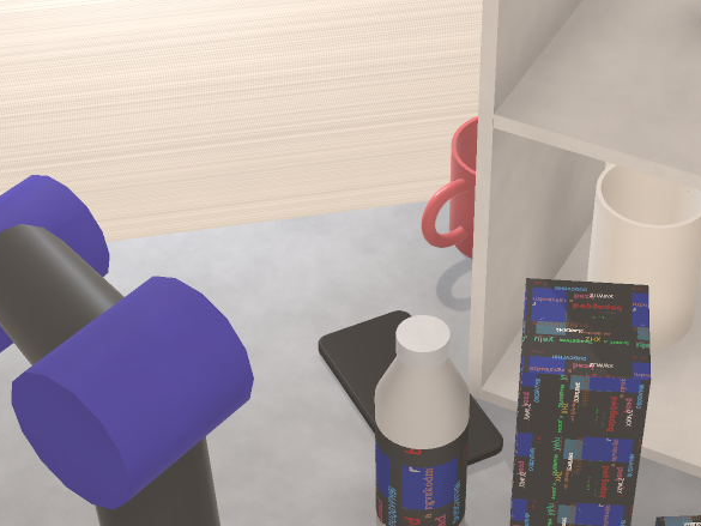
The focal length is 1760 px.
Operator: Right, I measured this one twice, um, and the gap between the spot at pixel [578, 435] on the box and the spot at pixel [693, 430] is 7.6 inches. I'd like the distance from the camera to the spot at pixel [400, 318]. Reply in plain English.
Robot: In camera coordinates, the spot at pixel [400, 318] has a depth of 45.3 inches.
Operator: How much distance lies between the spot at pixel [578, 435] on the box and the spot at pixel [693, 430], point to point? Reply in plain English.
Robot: Straight-line distance, the spot at pixel [578, 435] on the box to the spot at pixel [693, 430]: 7.6 inches.
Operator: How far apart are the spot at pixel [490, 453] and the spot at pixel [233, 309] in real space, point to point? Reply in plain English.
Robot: A string stretched from the spot at pixel [490, 453] to the spot at pixel [233, 309] would measure 8.4 inches.
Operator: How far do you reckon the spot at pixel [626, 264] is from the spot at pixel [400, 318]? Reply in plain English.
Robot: Between the spot at pixel [626, 264] and the spot at pixel [400, 318], the distance is 6.2 inches.
